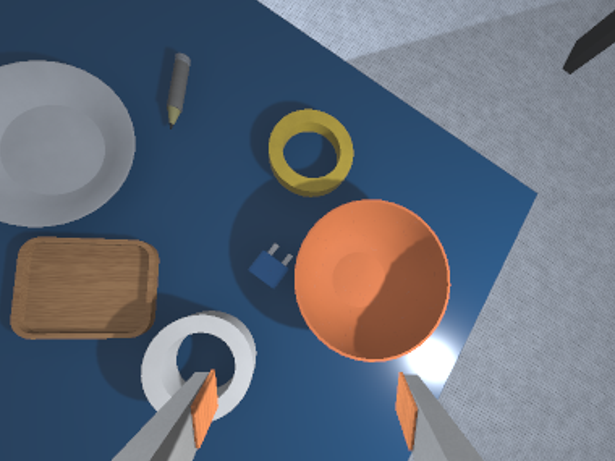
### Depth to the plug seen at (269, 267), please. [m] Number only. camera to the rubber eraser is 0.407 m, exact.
0.359

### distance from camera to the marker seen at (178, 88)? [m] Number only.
0.399

